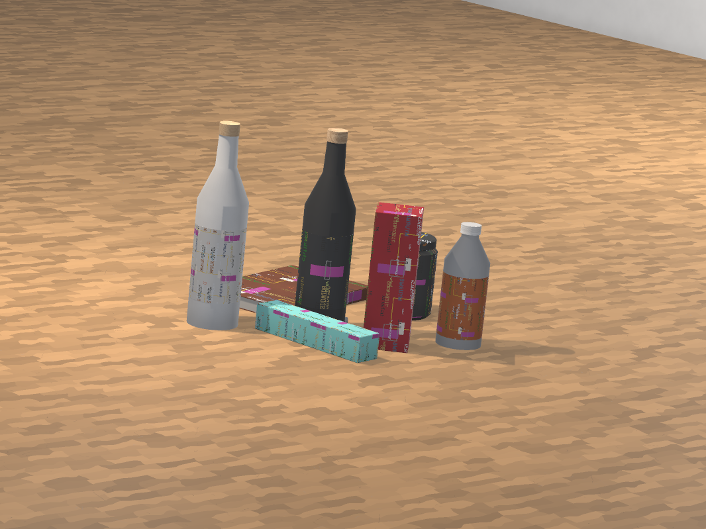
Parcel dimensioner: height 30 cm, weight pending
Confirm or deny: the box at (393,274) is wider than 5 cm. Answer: yes
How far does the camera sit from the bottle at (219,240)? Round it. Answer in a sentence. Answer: The bottle at (219,240) sits 371 cm from the camera.
